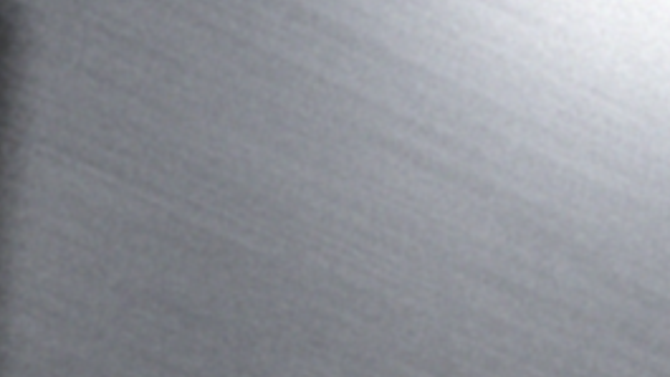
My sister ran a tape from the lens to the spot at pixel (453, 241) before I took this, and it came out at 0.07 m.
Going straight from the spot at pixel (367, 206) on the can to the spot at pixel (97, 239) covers 0.016 m.
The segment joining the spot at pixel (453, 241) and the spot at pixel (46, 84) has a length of 0.026 m.
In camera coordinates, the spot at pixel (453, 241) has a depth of 0.07 m.
